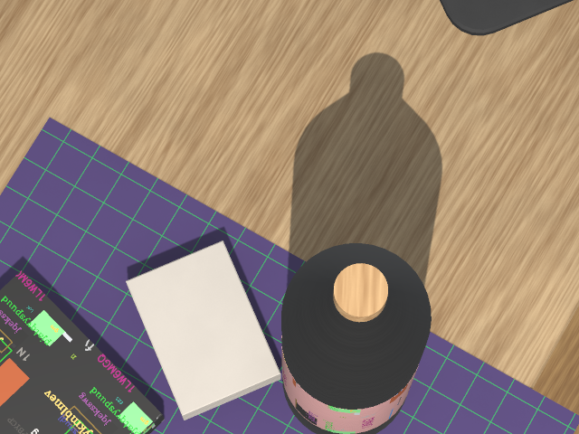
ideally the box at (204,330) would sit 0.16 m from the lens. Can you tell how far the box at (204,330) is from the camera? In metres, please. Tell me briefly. Roughly 1.43 m.
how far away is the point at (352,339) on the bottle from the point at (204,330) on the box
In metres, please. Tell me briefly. The distance is about 0.27 m.
